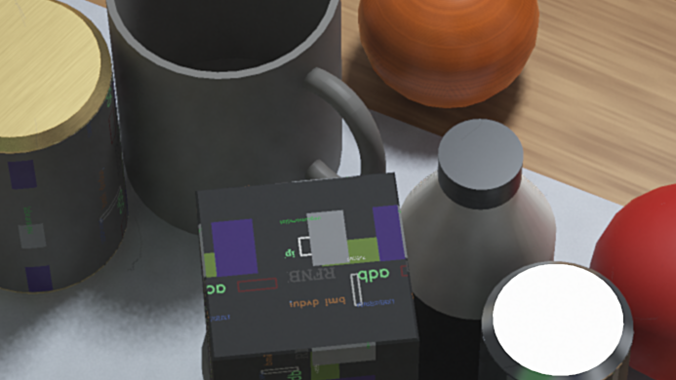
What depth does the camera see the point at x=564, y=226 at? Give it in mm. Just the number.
1290

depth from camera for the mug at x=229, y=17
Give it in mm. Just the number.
1307

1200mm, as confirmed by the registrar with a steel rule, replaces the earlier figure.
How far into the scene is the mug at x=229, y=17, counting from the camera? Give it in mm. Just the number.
1200

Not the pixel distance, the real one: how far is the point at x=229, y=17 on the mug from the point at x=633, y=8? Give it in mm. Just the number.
162

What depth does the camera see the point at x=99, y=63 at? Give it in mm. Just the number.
1102

